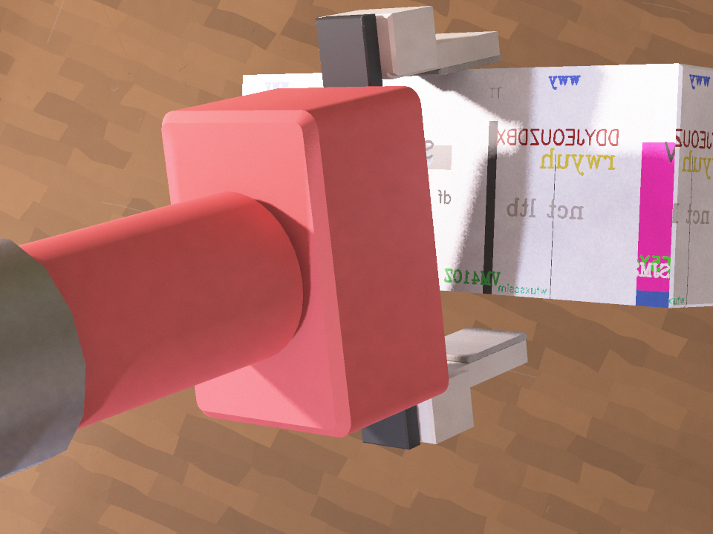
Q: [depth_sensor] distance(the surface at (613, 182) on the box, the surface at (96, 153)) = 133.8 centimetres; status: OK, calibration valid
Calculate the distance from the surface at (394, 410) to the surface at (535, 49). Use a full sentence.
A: From the surface at (394, 410) to the surface at (535, 49) it is 137.5 centimetres.
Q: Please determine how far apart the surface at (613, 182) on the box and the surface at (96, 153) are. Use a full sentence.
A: A string stretched from the surface at (613, 182) on the box to the surface at (96, 153) would measure 133.8 centimetres.
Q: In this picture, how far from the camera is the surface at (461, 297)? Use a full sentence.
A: In camera coordinates, the surface at (461, 297) has a depth of 185.4 centimetres.
